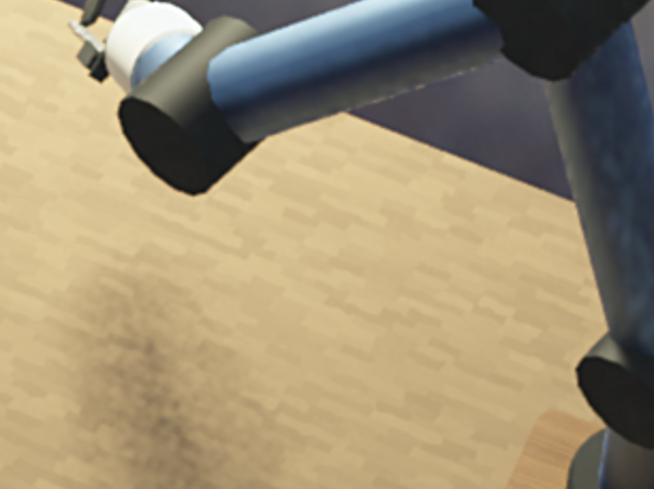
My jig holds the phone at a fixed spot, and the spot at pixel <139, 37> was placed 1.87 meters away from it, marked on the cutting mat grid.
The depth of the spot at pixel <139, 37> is 1.87 meters.
